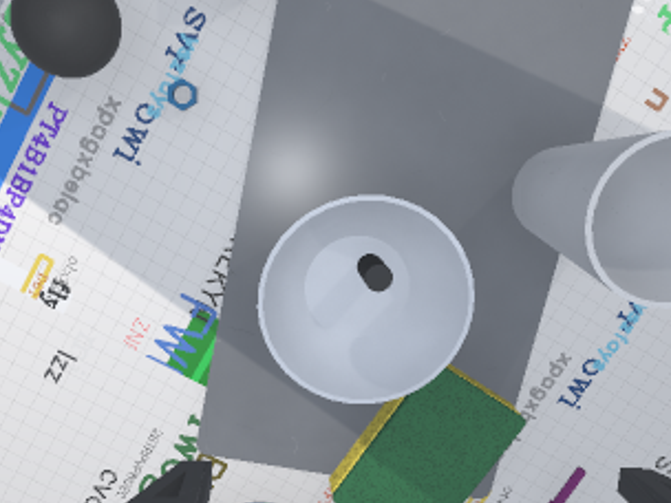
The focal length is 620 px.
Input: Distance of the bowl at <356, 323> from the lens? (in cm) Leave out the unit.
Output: 39.5
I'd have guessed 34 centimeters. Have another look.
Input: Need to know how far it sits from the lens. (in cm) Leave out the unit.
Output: 39.5
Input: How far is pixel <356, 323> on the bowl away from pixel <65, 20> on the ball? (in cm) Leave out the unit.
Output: 23.9
